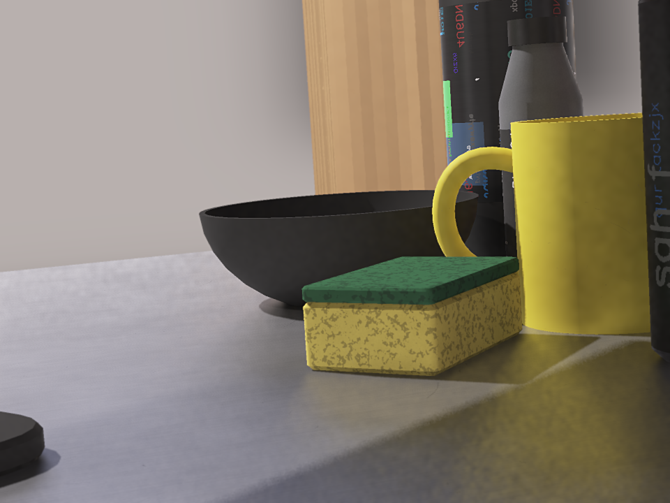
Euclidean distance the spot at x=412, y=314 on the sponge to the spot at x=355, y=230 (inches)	5.4
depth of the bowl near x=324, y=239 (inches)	24.1
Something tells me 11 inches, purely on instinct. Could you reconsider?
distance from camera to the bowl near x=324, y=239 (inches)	24.1
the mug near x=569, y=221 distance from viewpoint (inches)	21.2
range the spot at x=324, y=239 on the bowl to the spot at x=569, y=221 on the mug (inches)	4.9
